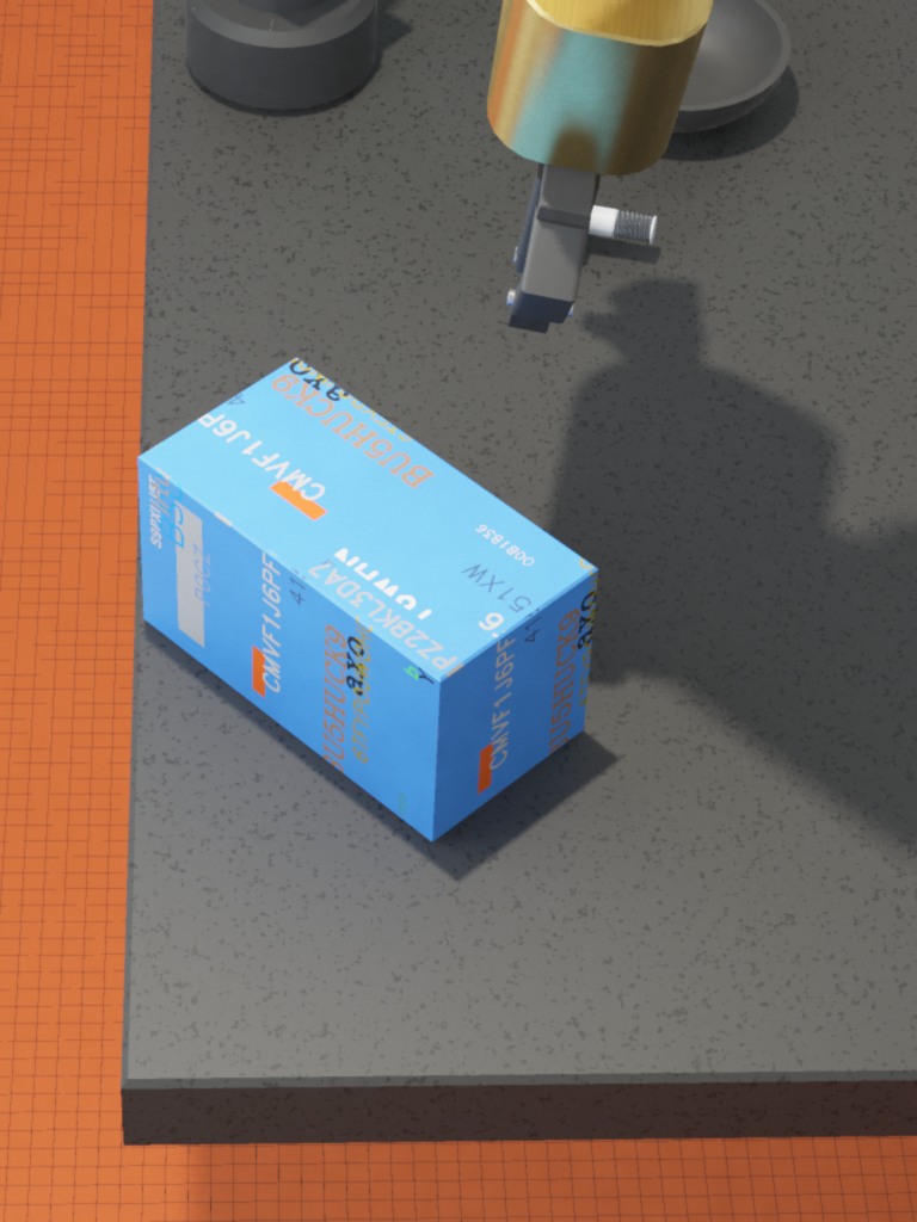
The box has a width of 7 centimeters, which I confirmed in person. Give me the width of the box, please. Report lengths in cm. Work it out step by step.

True size ≈ 7.0 cm (as stated)
Answer: 7.0 cm
